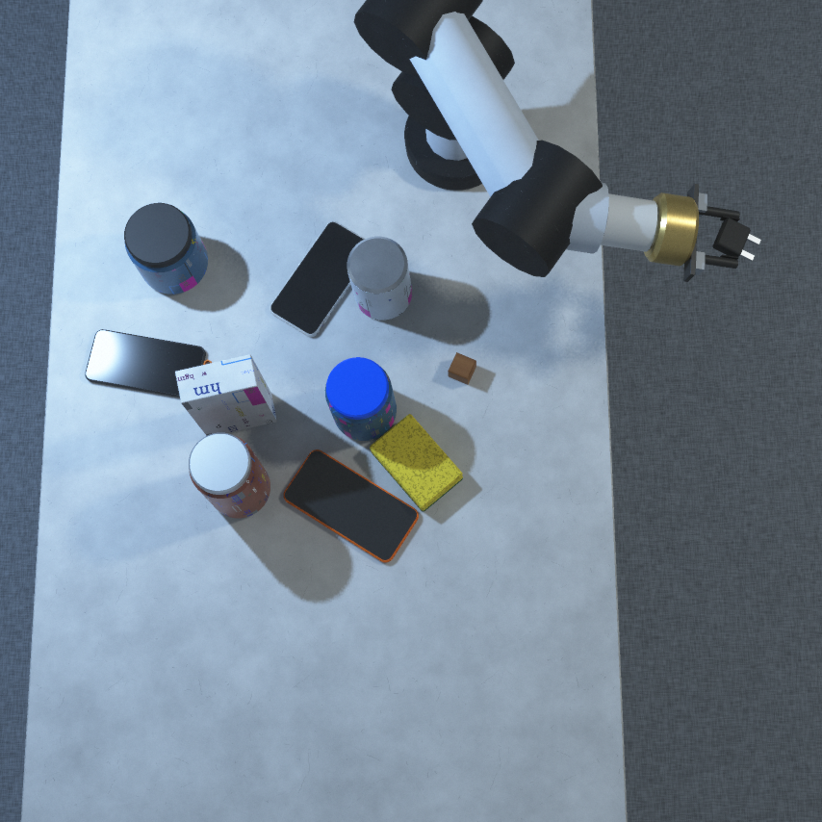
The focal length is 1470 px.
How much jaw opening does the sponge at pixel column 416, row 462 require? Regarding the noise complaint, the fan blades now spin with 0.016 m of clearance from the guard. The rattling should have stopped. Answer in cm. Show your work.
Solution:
Depth ≈ 180.1 cm
Edges: (396, 480), (436, 445)
Apparent size = √((436 - 396)² + (480 - 445)²) = 53 px
Actual size = depth × apparent size / focal length = 180.1 × 53 / 1470 = 6.5 cm
